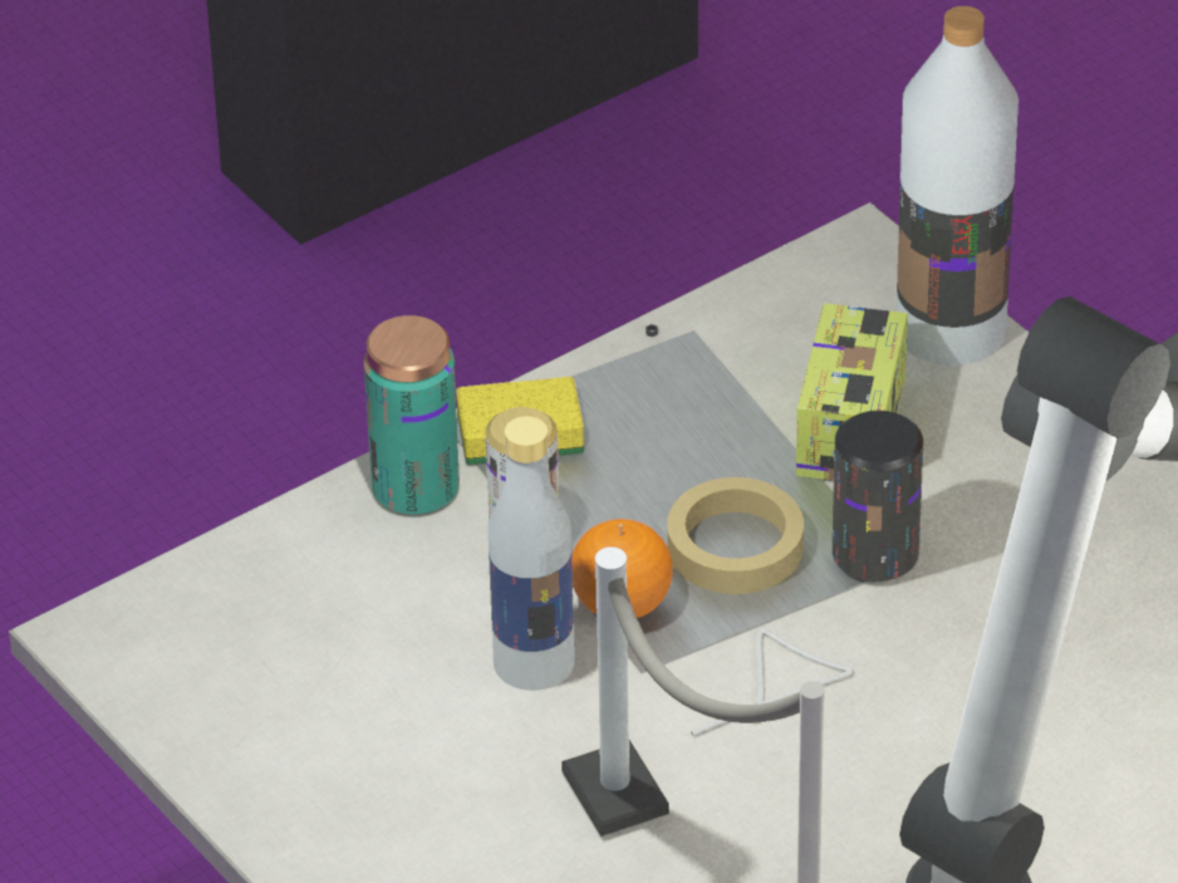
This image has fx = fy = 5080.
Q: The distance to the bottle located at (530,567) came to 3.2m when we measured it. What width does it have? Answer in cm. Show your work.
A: Distance = 320.0 cm (your figure)
Opposite edges: (488, 555), (570, 552)
Apparent size = sqrt((570 - 488)^2 + (555 - 552)^2) = 82 px
Real size = distance * apparent size / focal length = 320.0 * 82 / 5080 = 5.2 cm
